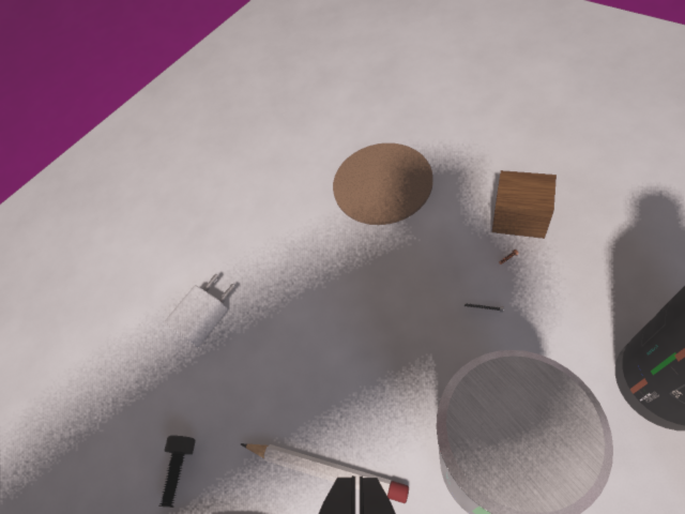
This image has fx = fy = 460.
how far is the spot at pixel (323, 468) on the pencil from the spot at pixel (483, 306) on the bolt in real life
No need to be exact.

around 6 in

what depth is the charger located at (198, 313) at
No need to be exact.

around 14 in

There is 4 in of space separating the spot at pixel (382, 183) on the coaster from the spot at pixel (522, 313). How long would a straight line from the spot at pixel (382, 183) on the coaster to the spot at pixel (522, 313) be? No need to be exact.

4 in

